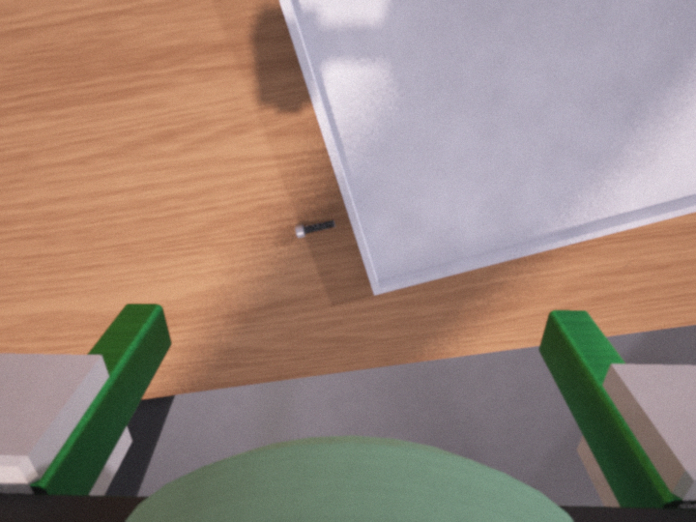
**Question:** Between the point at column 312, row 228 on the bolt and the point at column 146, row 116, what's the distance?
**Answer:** 0.083 metres

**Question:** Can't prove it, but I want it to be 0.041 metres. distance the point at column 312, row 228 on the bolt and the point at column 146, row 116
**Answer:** 0.083 metres

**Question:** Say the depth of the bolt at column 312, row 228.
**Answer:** 0.207 metres

